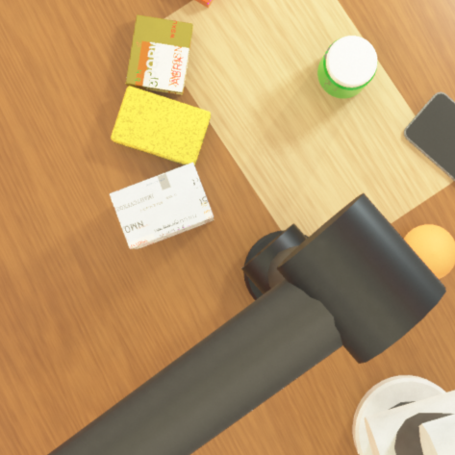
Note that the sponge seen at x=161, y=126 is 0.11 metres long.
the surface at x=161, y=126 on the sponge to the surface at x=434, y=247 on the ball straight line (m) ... 0.37
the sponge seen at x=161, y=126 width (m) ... 0.07
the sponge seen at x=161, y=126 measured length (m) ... 0.11
